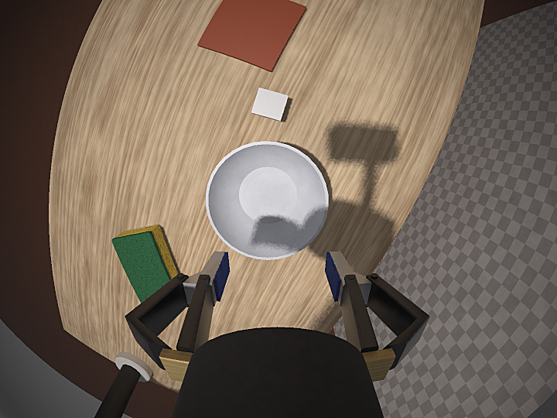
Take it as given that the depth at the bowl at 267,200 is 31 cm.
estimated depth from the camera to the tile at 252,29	24 cm
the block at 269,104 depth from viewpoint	26 cm
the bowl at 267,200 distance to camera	31 cm
